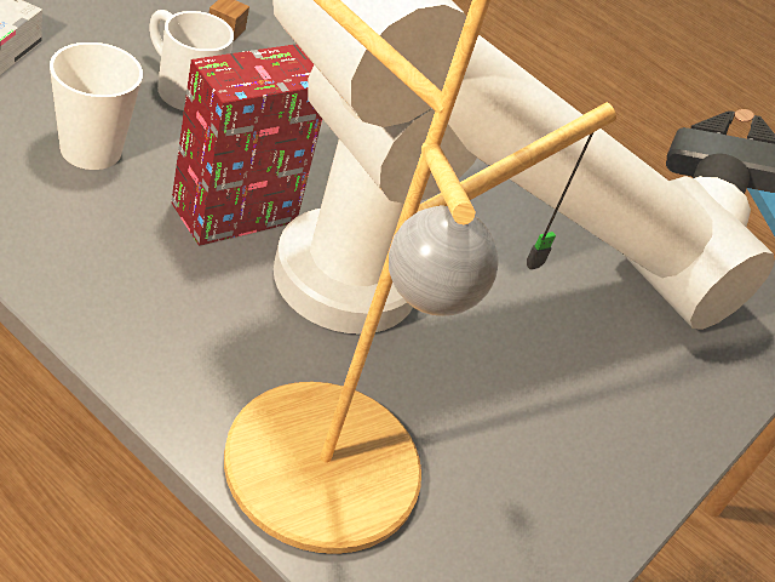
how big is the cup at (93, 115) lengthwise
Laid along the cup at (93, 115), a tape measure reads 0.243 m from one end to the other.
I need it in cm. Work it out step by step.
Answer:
True size = 24.3 cm (from the question)
No estimate is needed, so the answer is 24.3 cm.
